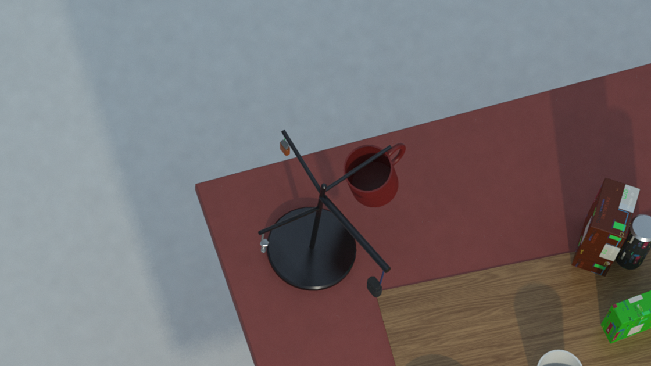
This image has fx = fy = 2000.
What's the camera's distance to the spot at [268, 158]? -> about 4.62 m
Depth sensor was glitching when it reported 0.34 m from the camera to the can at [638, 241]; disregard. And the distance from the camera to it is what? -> about 3.47 m
